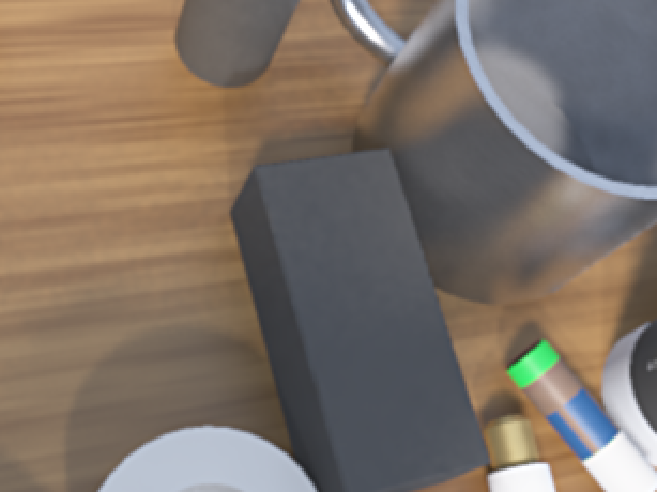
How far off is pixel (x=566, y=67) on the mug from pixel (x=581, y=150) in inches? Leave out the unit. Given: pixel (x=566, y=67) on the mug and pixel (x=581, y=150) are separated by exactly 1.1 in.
1.1
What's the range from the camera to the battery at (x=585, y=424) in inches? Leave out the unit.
11
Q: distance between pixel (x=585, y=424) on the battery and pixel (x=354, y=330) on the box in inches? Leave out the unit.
3
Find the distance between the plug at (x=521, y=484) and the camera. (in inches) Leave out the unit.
10.5
